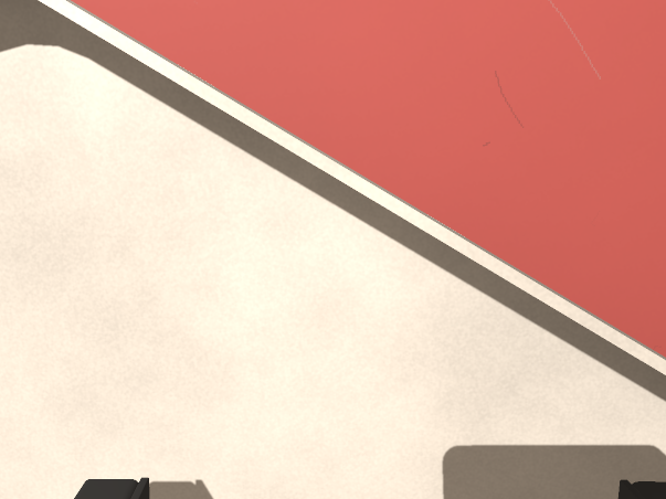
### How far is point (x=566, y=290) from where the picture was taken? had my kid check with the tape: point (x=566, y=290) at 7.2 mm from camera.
That 7.2 mm doesn't fit this picture. I'd estimate 137 mm.

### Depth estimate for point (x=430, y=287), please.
The camera is 133 mm from point (x=430, y=287).

